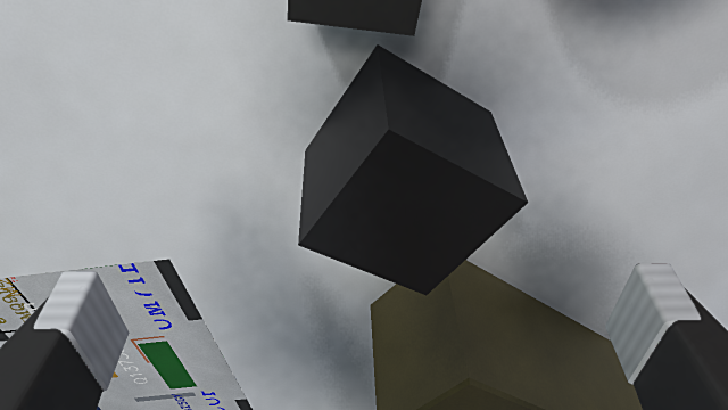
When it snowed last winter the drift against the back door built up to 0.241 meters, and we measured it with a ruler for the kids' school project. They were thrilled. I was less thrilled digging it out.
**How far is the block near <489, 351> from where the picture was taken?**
~0.204 meters

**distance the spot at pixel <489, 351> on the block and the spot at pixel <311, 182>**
~0.097 meters

